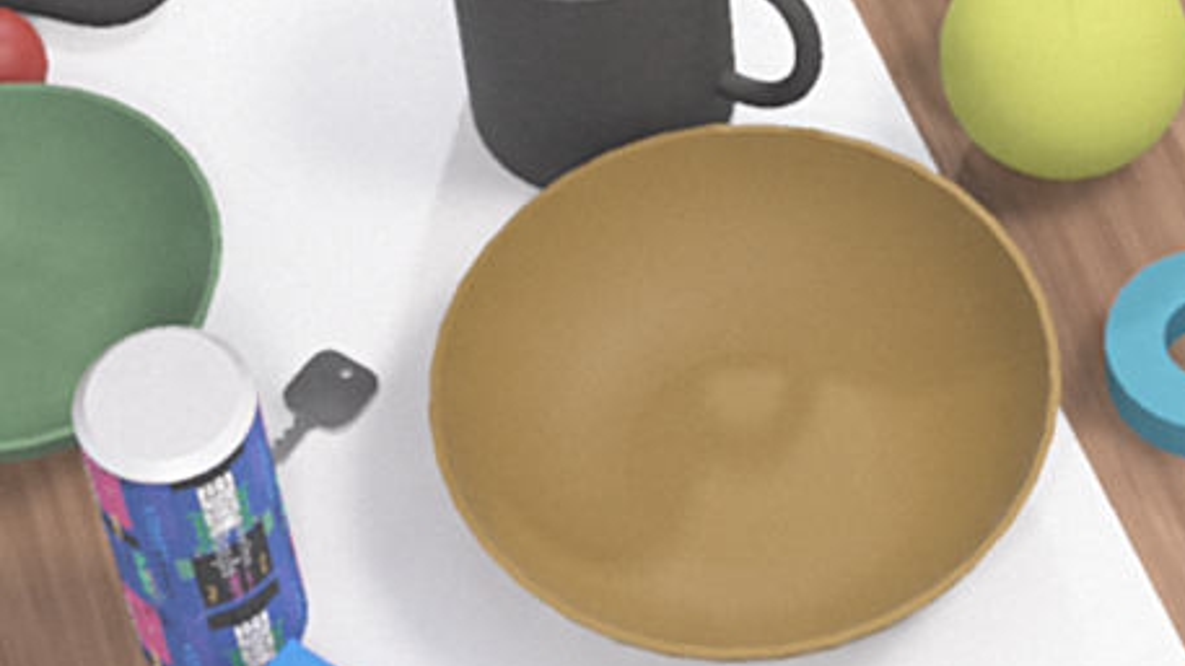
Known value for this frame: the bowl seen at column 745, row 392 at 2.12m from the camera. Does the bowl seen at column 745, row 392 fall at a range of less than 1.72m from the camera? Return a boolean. false
